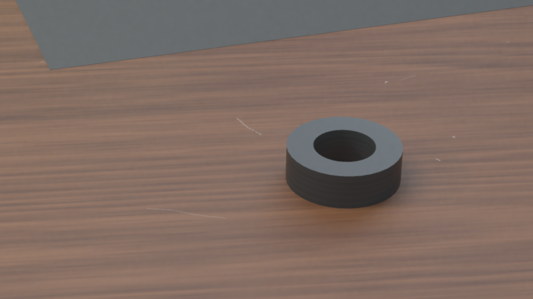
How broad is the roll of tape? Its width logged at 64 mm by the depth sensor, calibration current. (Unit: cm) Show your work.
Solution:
Actual span ~ 6.4 cm (as stated)
So the width is 6.4 cm.
